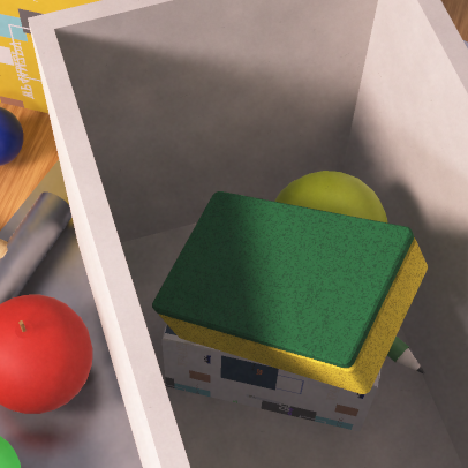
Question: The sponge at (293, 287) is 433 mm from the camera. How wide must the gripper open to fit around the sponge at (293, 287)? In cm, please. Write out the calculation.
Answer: Depth ~ 43.3 cm (your figure)
Edges: (265, 363), (313, 209)
Apparent span = sqrt((313 - 265)**2 + (363 - 209)**2) = 161 px
Focal length ~ 1000 px
Actual span = depth * apparent span / focal length = 43.3 * 161 / 1000 = 7.0 cm
